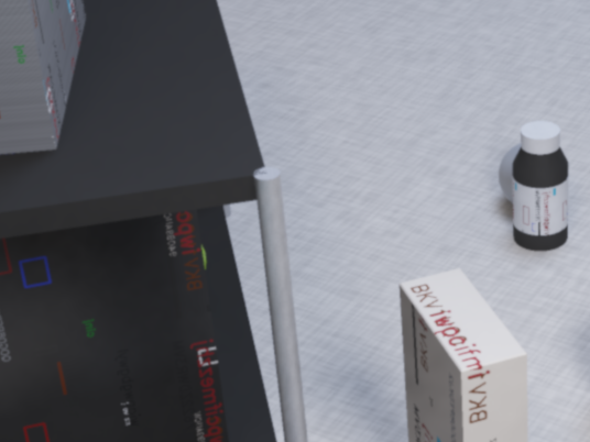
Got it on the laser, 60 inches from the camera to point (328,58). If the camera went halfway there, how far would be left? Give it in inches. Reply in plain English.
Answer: That would be 30 inches.
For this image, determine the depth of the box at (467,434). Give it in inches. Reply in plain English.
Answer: Relative to the camera, the box at (467,434) sits at a depth of 31.5 inches.
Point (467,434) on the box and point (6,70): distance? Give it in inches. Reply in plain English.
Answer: The segment joining point (467,434) on the box and point (6,70) has a length of 11.9 inches.
